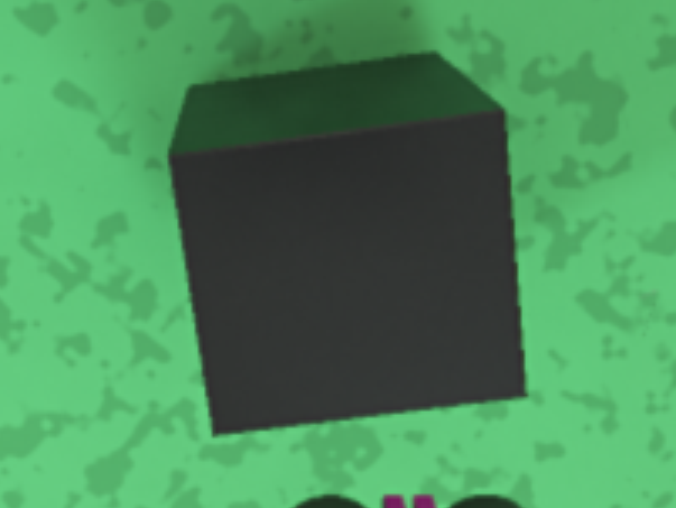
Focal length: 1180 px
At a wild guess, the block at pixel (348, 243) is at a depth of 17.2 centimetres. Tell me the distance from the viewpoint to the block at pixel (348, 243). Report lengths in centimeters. approx. 19 centimetres
